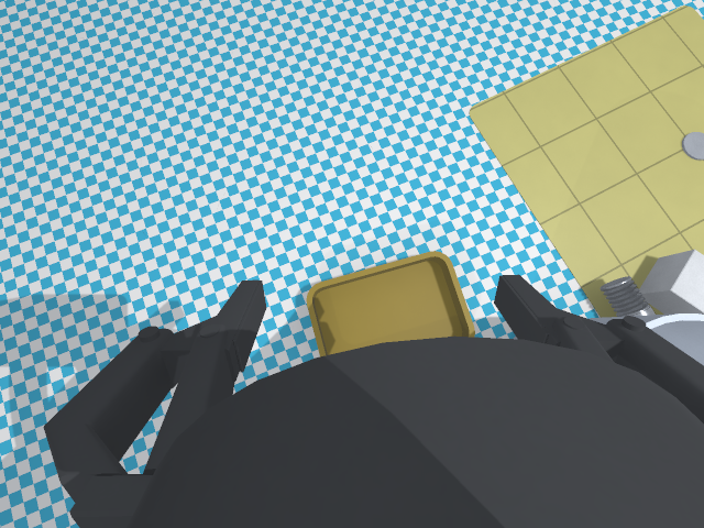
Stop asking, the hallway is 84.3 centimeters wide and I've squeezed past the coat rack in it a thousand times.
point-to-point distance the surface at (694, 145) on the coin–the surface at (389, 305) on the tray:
27.7 centimeters.
